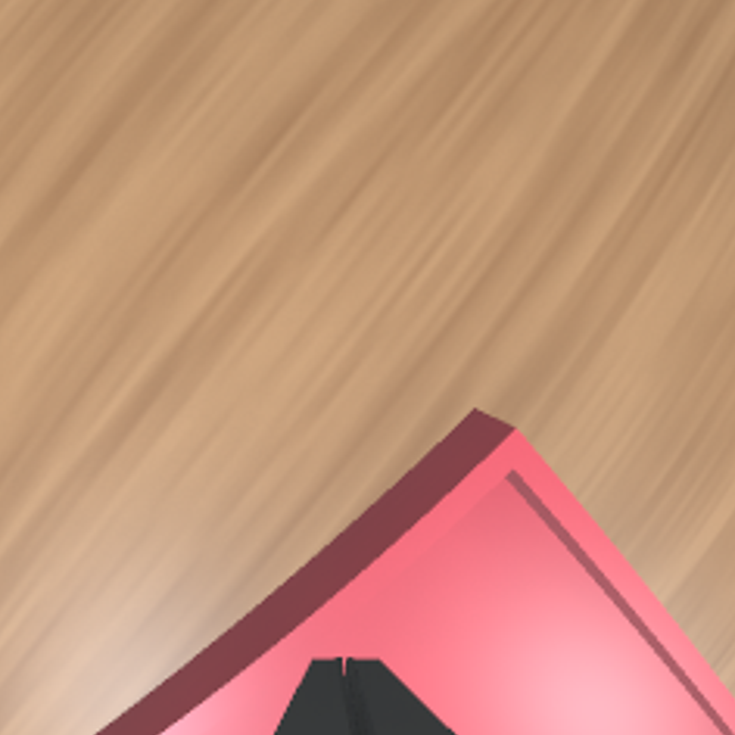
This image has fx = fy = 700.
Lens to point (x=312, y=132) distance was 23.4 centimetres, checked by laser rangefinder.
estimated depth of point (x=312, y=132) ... 23.4 centimetres
